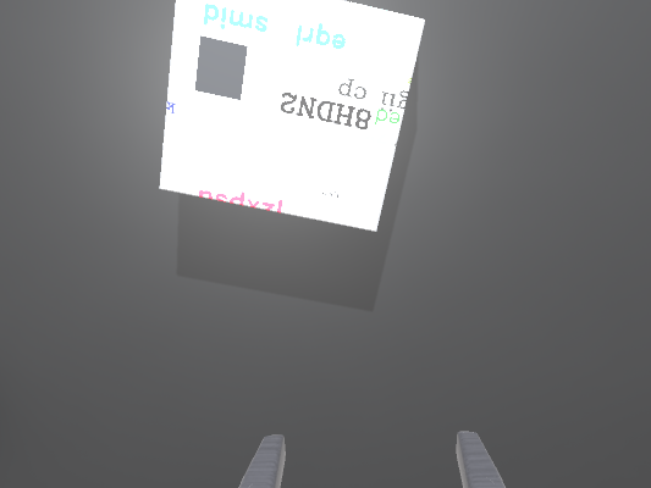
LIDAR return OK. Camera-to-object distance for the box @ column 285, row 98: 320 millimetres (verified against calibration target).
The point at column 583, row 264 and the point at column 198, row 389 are 276 millimetres apart.
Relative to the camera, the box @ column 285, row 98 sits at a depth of 320 millimetres.
